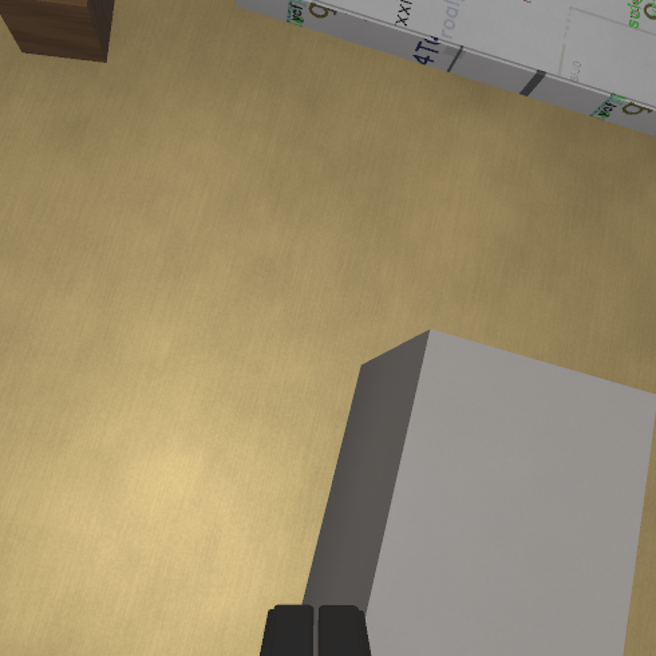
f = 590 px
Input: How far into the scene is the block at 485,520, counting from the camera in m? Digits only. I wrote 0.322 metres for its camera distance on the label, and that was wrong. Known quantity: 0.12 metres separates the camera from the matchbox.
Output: 0.124
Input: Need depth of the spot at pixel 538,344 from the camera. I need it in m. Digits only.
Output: 0.213
